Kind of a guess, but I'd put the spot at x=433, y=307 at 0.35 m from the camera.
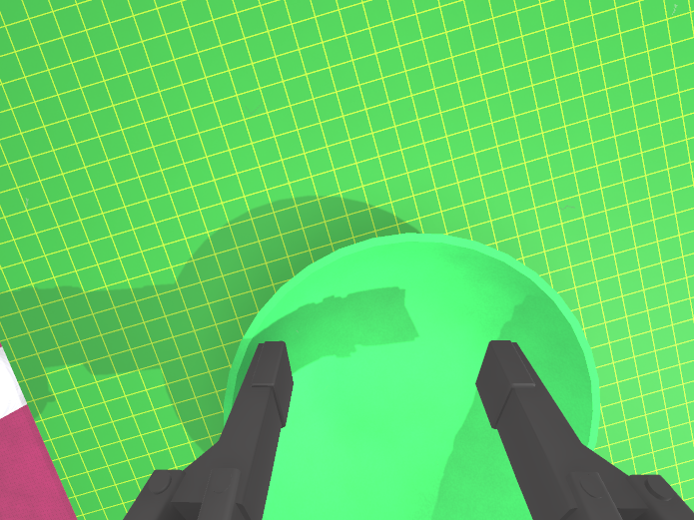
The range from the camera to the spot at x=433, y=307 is 0.142 m.
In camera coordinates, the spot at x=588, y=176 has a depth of 0.142 m.
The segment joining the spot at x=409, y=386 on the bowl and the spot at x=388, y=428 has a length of 0.023 m.
